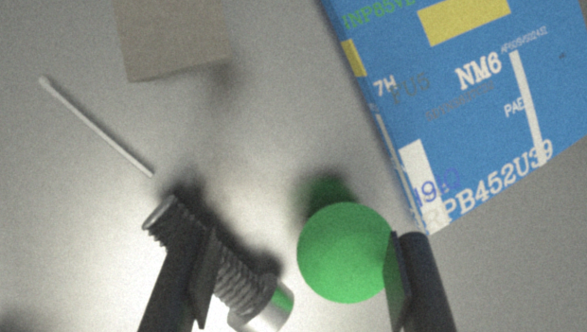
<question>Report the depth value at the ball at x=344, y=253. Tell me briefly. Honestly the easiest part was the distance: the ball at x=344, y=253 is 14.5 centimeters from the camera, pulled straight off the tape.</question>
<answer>Depth: 14.5 centimeters.</answer>
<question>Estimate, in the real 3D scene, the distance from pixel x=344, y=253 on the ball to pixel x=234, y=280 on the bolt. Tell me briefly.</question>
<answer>Straight line: 4.7 centimeters.</answer>
